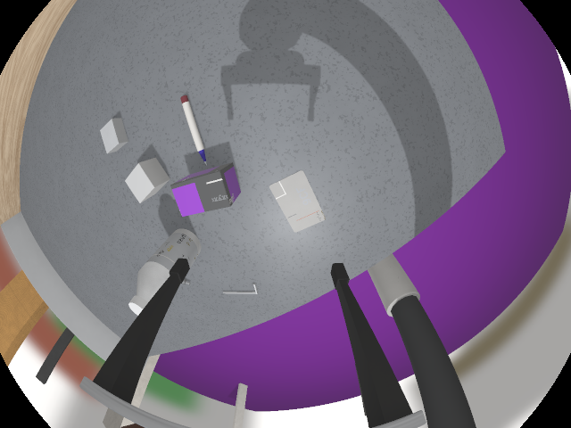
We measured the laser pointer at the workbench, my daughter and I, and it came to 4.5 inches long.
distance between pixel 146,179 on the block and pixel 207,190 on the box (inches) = 4.2
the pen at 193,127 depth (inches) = 9.3
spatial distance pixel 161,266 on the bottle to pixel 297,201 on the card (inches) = 8.5
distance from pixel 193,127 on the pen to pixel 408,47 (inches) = 13.6
